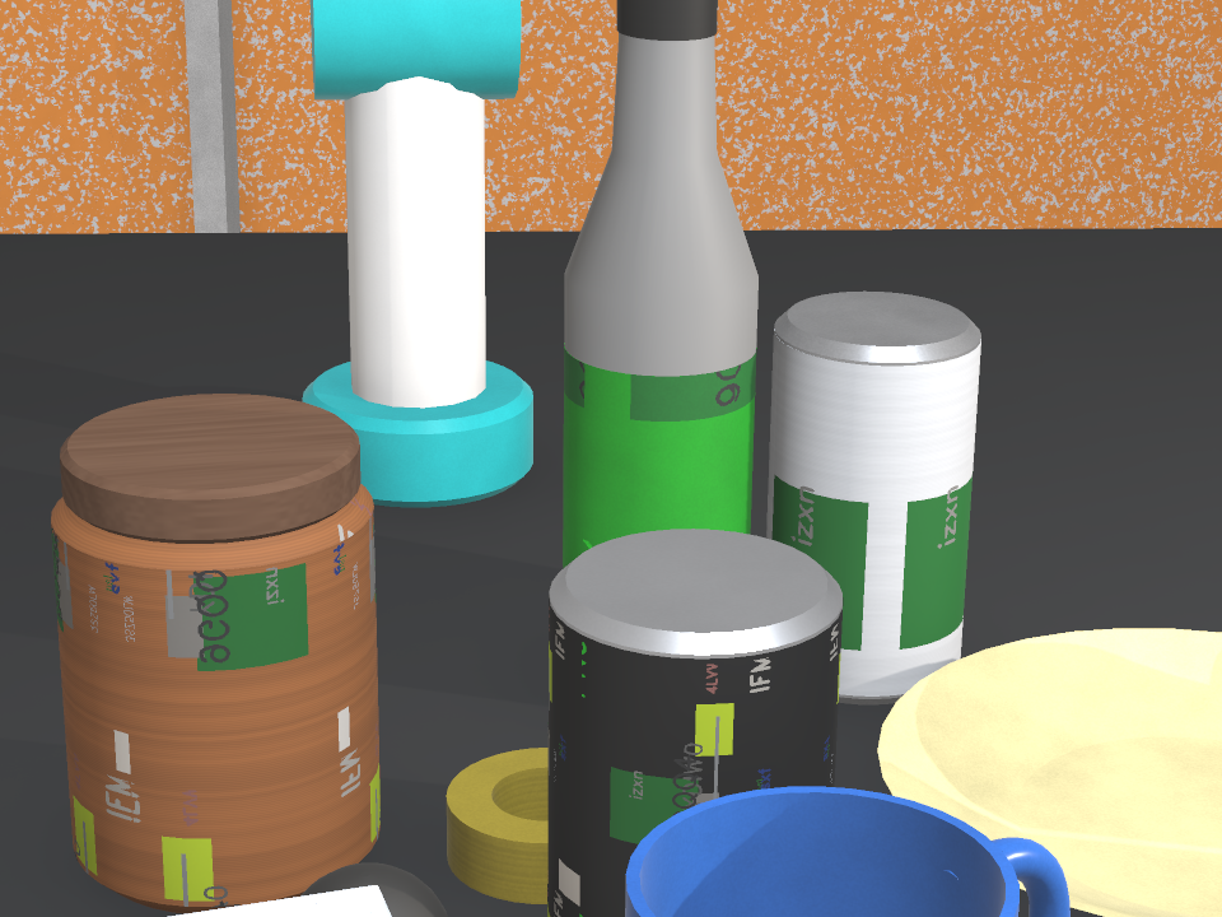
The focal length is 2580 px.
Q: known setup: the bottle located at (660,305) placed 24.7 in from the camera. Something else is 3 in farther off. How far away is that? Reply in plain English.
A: Going by the figure you gave, it's 27.7 in.
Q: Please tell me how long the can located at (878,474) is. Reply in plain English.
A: 4.3 in.
